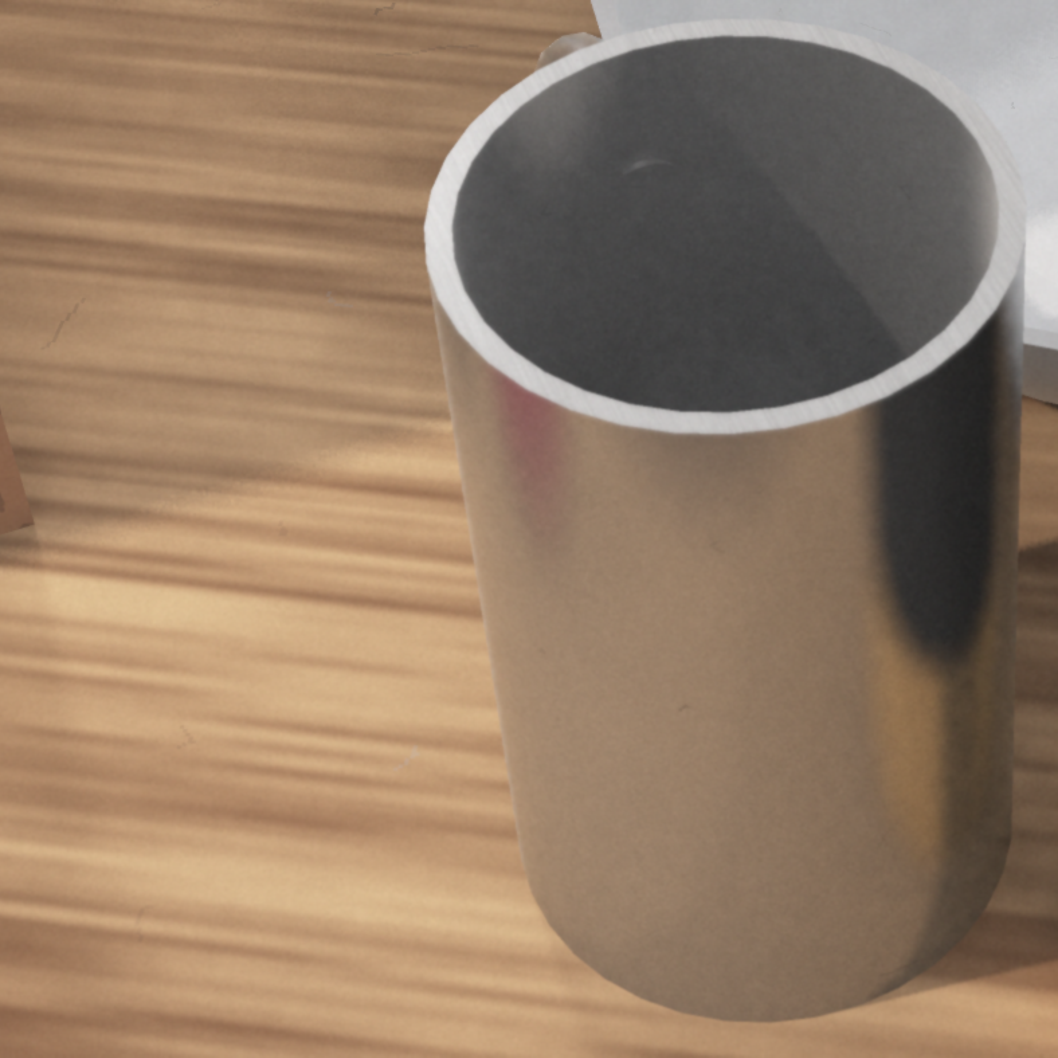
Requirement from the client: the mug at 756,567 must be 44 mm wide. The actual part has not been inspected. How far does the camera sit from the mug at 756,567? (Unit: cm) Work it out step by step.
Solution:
Actual size ≈ 6.4 cm
Endpoints: (466, 514), (1018, 526)
Size in pixels = √((1018 − 466)² + (526 − 514)²) = 552 px
Focal length ≈ 3400 px
Distance from the camera = focal length × actual size ÷ size in pixels = 3400 × 6.4 ÷ 552 = 39.4 cm
